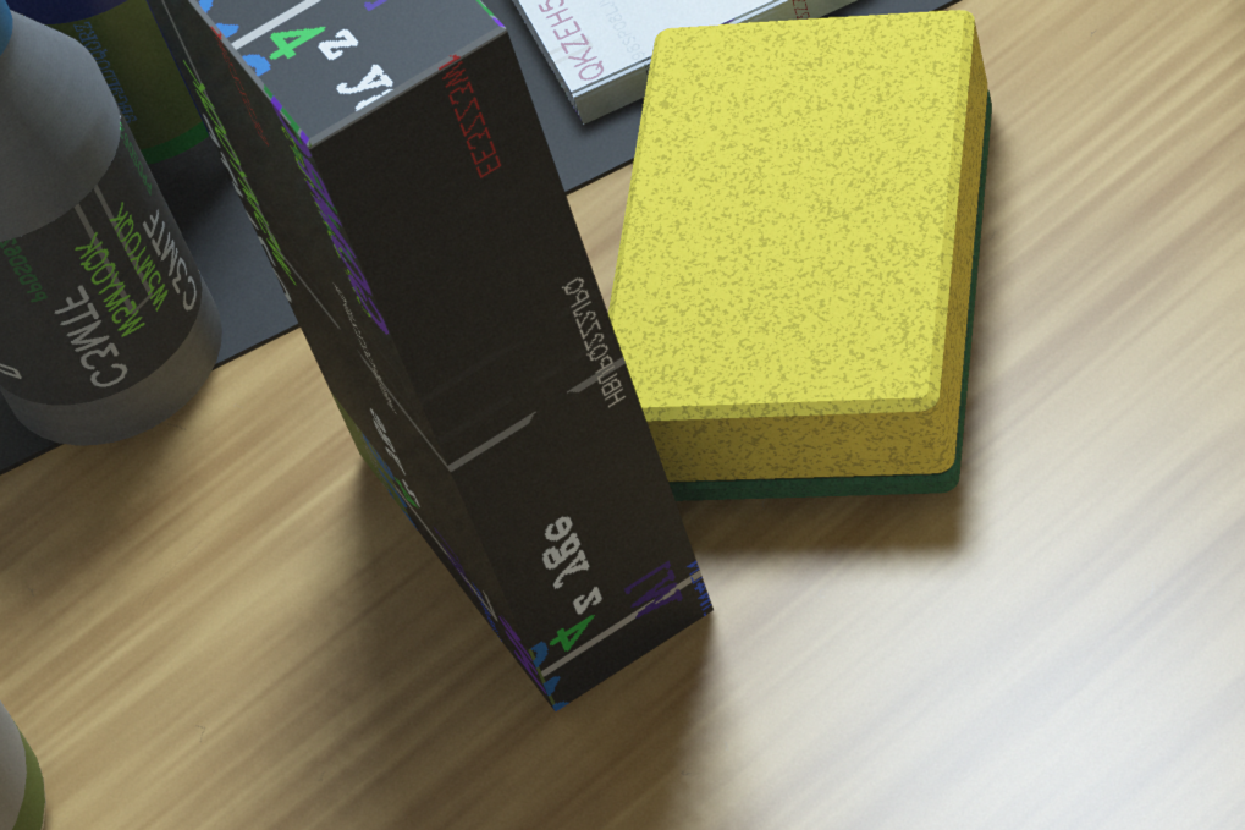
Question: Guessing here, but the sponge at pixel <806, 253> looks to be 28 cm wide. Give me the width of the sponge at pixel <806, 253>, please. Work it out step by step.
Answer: Distance from the camera ≈ 74.6 cm
Edge pixels: (621, 237), (976, 269)
Apparent size = √((976 - 621)² + (269 - 237)²) = 356 px
Focal length ≈ 3470 px
Real size = distance from the camera · apparent size / focal length = 74.6 · 356 / 3470 = 7.7 cm
